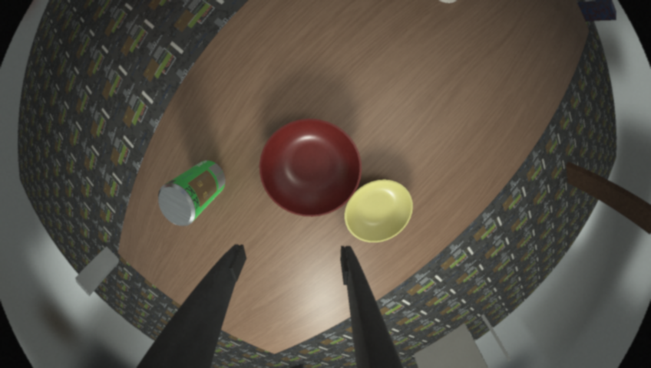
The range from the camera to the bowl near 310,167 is 35.2 centimetres.
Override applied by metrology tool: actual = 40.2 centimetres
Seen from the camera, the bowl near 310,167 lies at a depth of 40.2 centimetres.
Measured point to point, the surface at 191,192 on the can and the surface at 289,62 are 27.2 centimetres apart.
